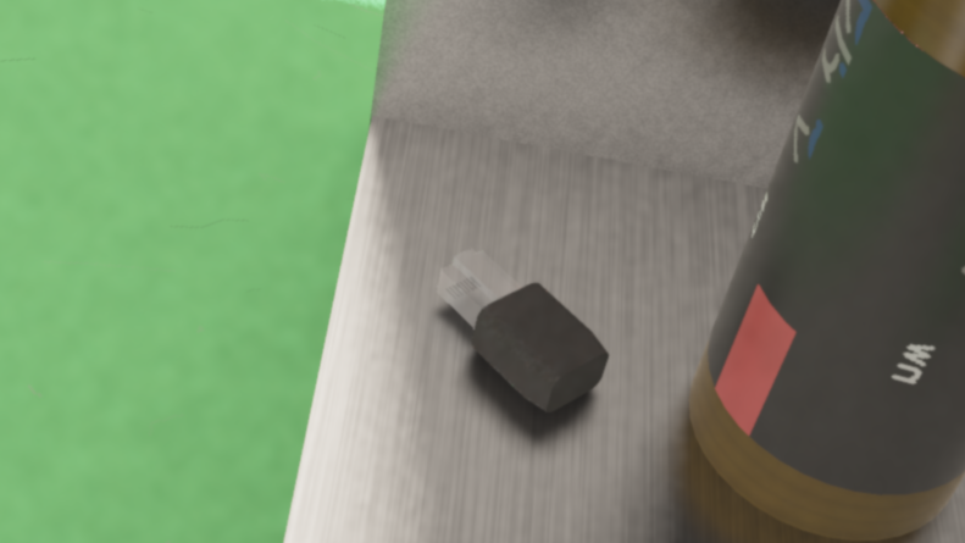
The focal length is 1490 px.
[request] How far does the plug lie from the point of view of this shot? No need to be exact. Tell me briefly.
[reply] 30 centimetres or so.
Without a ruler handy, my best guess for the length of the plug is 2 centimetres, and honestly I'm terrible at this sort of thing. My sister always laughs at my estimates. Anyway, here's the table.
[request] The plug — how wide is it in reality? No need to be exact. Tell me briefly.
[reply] Around 2 centimetres across.
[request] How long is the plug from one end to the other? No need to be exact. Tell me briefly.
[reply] Looks like 4 centimetres.
